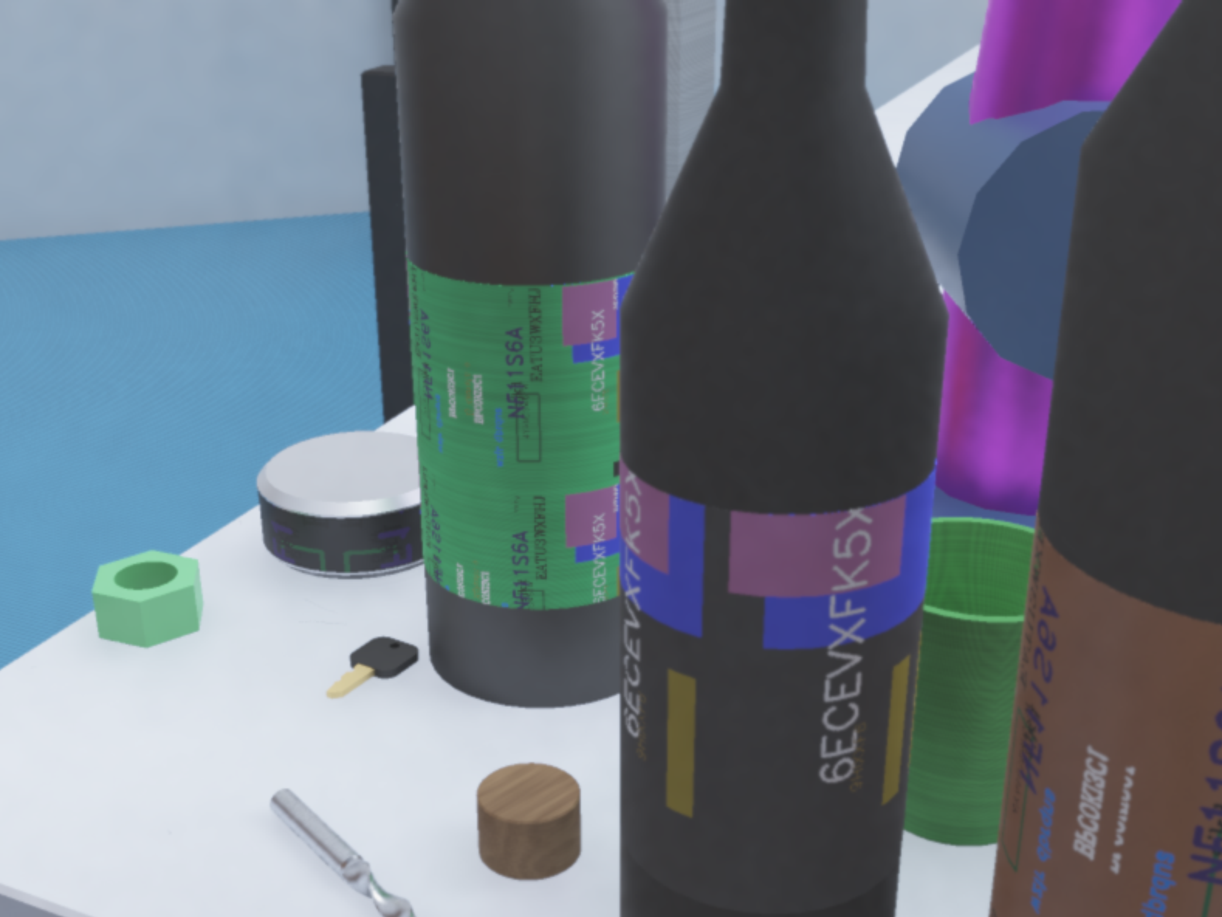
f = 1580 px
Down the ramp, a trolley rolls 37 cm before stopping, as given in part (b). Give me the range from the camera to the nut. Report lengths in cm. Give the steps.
Physical size ≈ 4.0 cm
Edge pixels: (95, 607), (201, 591)
Size in pixels = sqrt((201 - 95)^2 + (607 - 591)^2) = 107 px
Distance = focal length * physical size / size in pixels = 1580 * 4.0 / 107 = 59.1 cm
